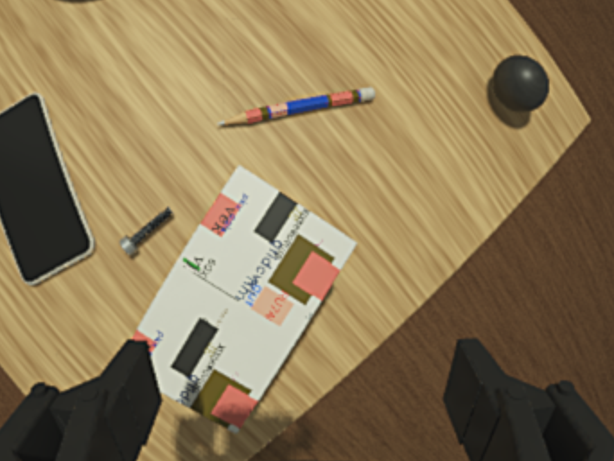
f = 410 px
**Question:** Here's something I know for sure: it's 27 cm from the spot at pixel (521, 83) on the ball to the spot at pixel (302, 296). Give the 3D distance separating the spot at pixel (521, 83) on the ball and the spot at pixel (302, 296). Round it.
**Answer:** 27 cm

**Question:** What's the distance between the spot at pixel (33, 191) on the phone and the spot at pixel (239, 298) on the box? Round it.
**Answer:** 20 cm

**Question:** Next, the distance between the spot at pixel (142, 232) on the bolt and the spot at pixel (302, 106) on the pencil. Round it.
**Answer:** 16 cm

